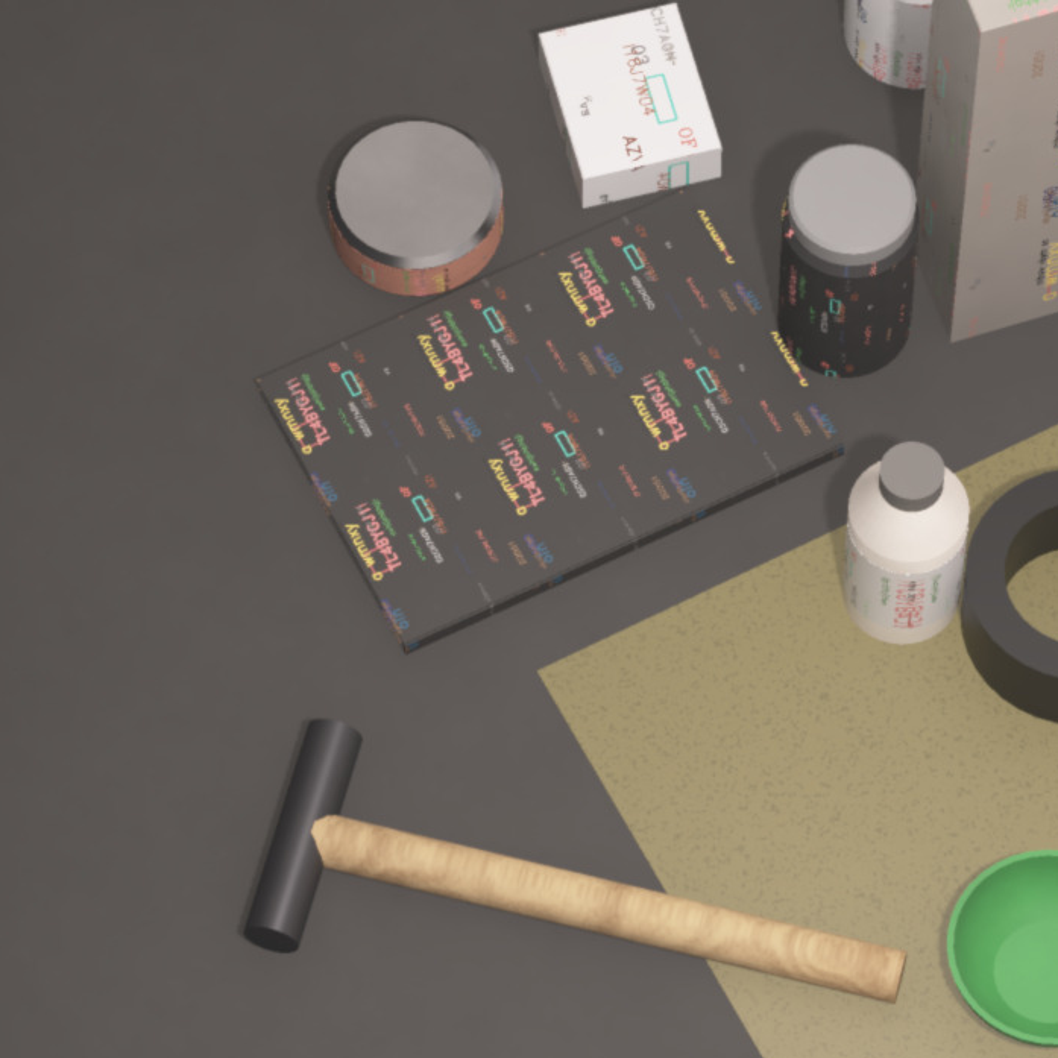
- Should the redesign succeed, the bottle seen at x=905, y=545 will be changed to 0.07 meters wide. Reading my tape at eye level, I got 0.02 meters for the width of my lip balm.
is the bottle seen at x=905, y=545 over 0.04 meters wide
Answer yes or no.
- yes
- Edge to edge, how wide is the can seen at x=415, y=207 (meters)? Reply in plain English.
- Close to 0.08 meters.
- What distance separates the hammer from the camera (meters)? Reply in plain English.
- Its depth is about 2.95 meters.
